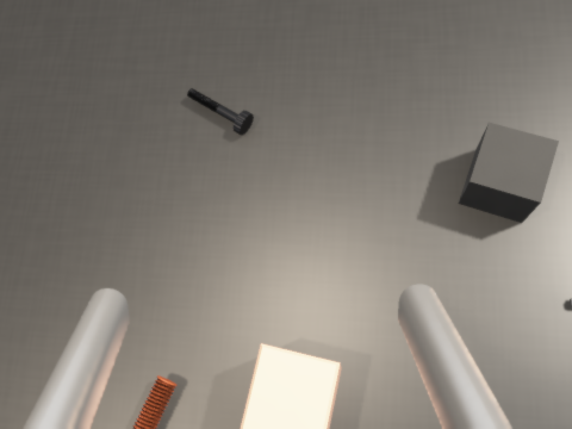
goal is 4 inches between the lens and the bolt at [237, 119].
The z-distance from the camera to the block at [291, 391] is 11 inches.
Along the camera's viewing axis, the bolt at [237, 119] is 14 inches out.
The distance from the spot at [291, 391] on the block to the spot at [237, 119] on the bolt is 6 inches.
